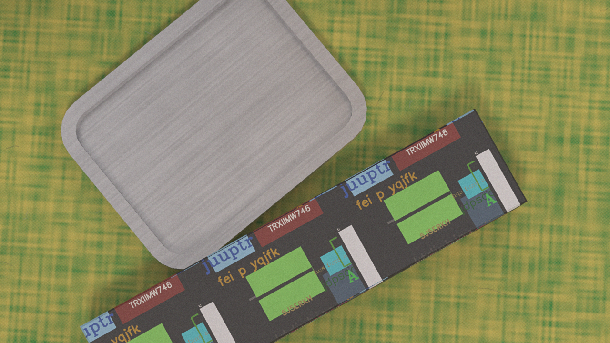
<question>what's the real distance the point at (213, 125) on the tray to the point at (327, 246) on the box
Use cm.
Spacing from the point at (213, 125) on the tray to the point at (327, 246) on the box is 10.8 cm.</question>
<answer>10.8</answer>
